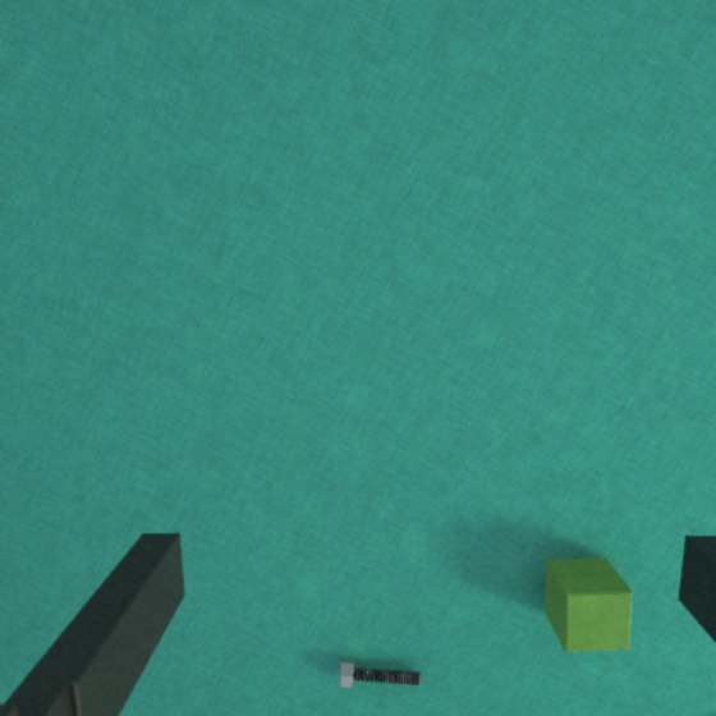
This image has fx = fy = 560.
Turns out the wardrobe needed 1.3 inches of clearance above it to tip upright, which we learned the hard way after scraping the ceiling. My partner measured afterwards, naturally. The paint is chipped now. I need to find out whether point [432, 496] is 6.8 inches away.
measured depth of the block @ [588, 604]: 11.4 inches.
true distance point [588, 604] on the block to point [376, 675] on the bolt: 5.1 inches.
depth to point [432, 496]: 12.4 inches.
